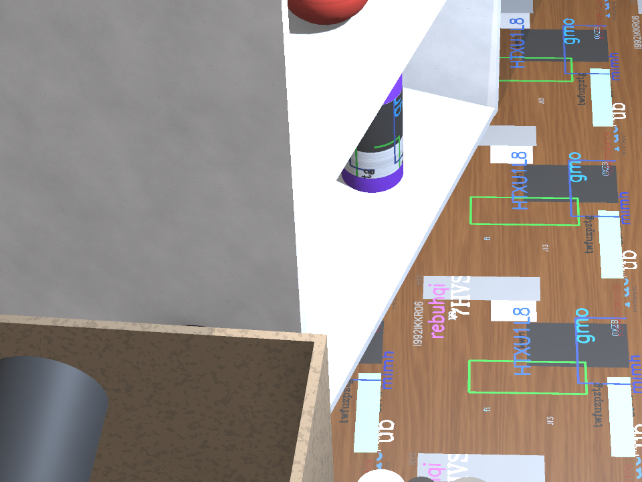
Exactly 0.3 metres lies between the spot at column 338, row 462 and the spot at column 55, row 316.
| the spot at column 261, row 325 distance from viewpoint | 1.9 metres. |
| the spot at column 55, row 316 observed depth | 2 metres. |
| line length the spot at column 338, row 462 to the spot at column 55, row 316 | 0.3 metres. |
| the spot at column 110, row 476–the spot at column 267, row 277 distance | 0.2 metres. |
